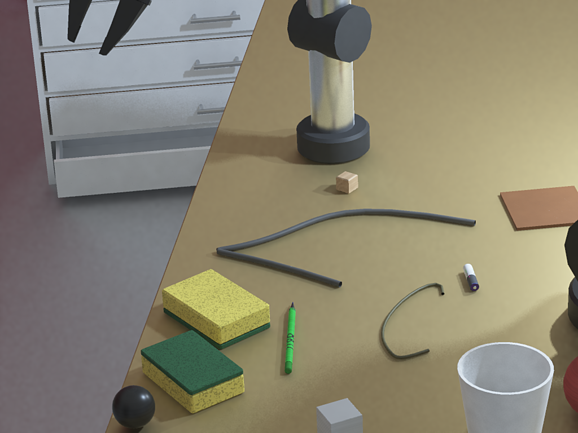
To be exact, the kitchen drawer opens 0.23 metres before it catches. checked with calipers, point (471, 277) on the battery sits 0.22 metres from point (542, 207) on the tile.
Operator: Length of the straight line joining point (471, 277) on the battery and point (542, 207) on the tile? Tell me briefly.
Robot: Between point (471, 277) on the battery and point (542, 207) on the tile, the distance is 0.22 metres.
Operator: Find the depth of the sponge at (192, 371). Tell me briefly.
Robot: The camera is separated from the sponge at (192, 371) by 2.02 metres.
